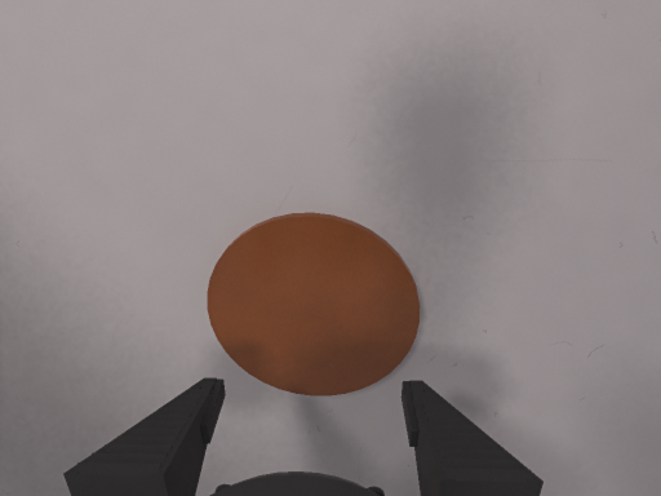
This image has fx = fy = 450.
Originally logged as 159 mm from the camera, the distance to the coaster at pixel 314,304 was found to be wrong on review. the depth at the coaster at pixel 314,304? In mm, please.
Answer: ~189 mm
